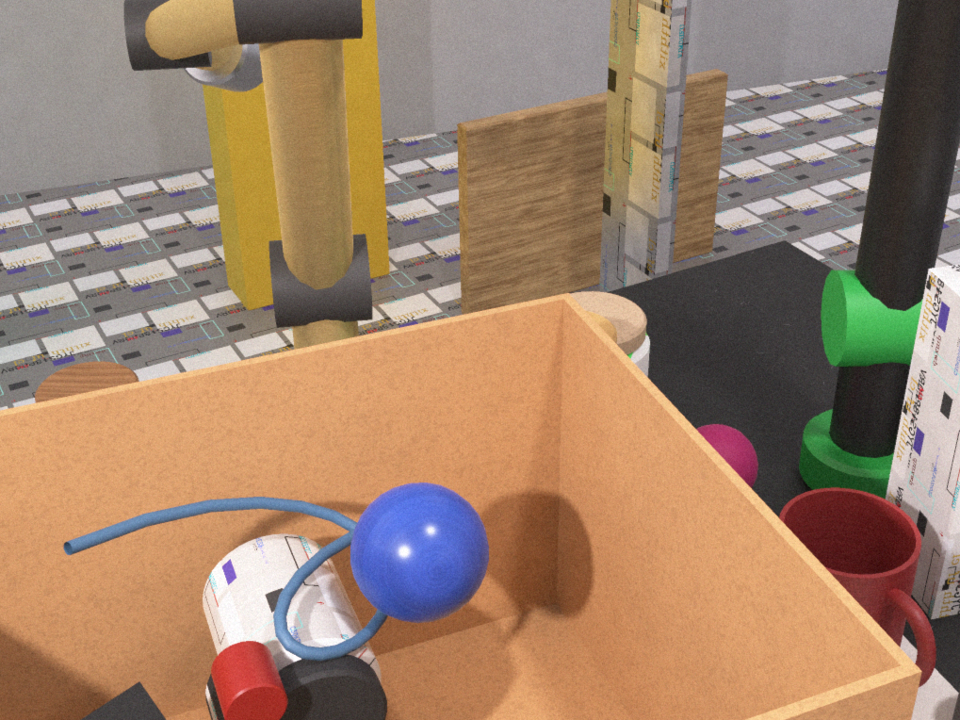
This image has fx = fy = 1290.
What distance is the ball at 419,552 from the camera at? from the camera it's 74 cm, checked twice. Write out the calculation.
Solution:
Distance ~ 74.0 cm (from the question)
Answer: 74.0 cm
